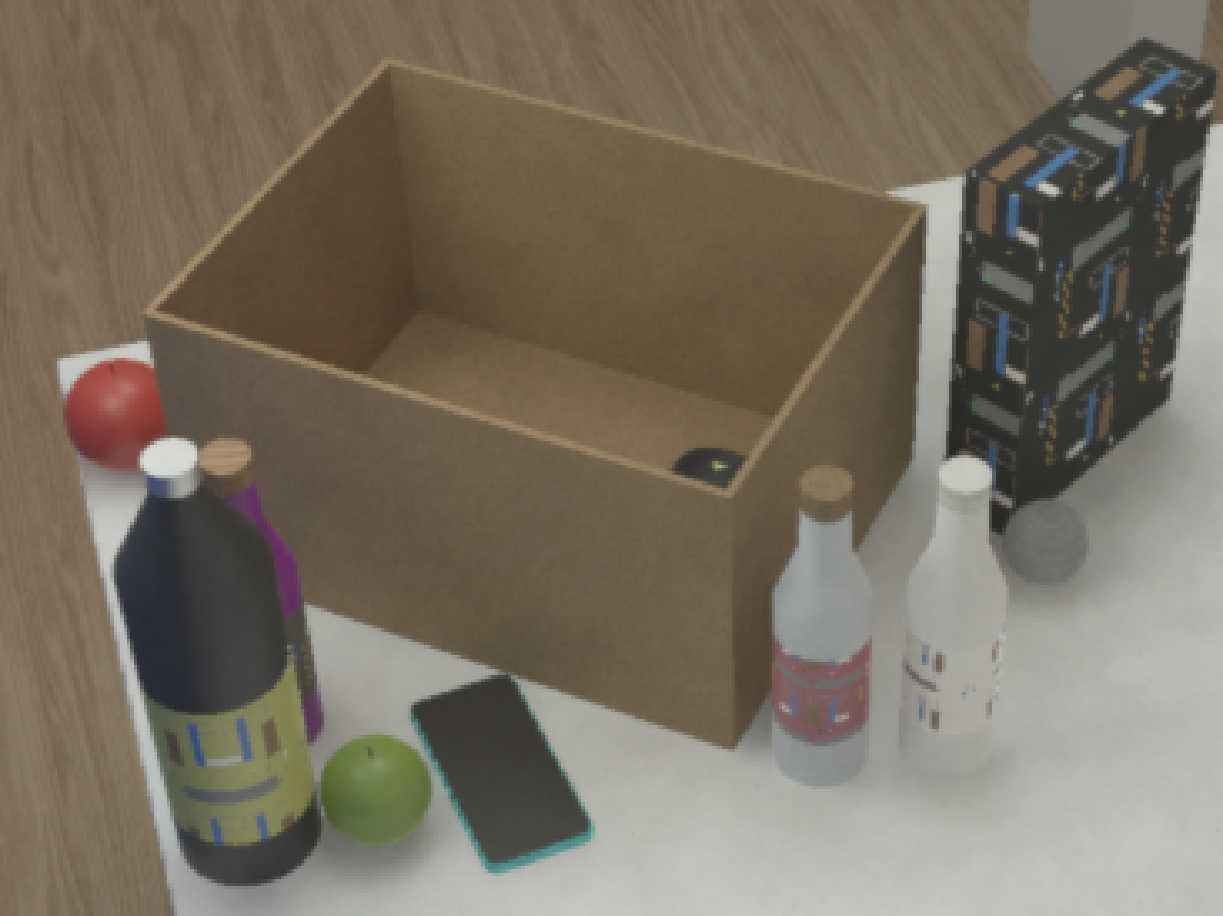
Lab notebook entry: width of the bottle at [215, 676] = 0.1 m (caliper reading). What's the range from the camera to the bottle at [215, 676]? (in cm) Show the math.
Actual size: about 10.0 cm, as given
Edge pixels: (137, 680), (290, 642)
Size in the image = sqrt((290 - 137)^2 + (680 - 642)^2) = 158 px
Focal length: about 2660 px
Distance from the camera = focal length * actual size / size in the image = 2660 * 10.0 / 158 = 168.4 cm
